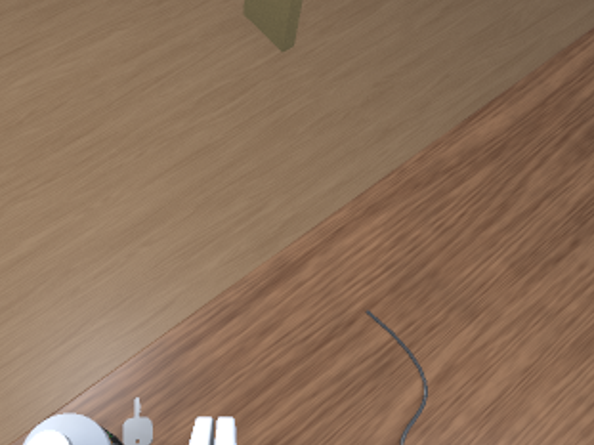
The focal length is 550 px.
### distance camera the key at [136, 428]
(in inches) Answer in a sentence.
It's 19.4 inches away.

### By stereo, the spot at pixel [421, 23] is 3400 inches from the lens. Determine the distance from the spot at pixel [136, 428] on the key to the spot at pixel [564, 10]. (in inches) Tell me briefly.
About 84.3 inches.

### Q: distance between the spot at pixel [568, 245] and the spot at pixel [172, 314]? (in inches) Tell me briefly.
Just about 37.6 inches.

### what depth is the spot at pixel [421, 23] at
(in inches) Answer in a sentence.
I think there's been a mix-up: it looks like 77.1 inches, not 3400 inches.

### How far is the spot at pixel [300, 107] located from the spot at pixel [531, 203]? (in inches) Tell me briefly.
roughly 43.9 inches

